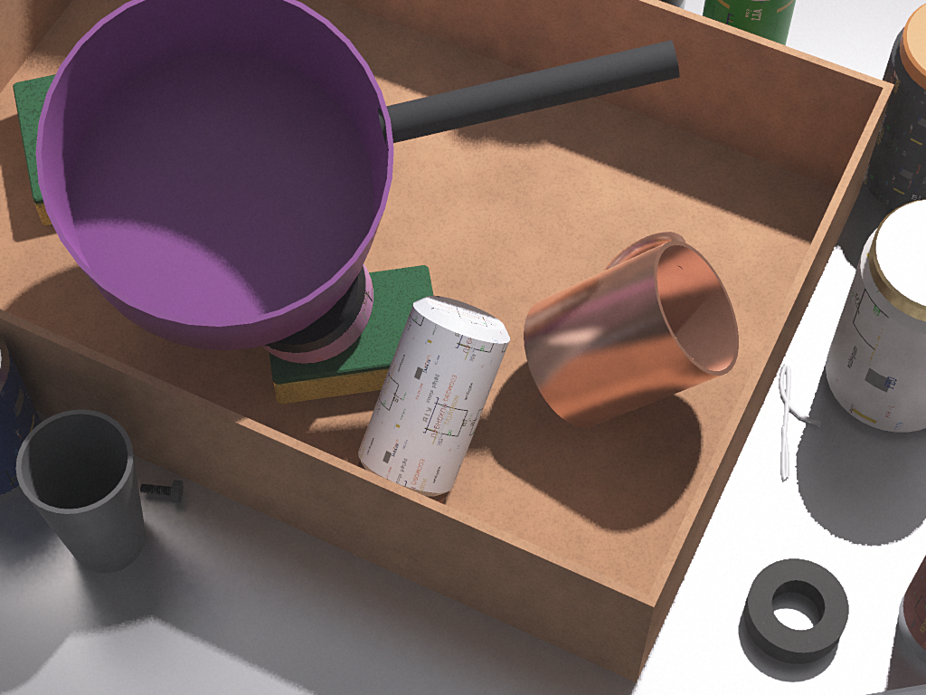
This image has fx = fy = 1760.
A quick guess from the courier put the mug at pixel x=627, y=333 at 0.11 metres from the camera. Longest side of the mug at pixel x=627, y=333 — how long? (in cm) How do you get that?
Distance ≈ 110.2 cm
Opposite edges: (529, 367), (725, 289)
Apparent size = √((725 - 529)² + (367 - 289)²) = 211 px
True size = distance × apparent size / focal length = 110.2 × 211 / 1760 = 13.2 cm
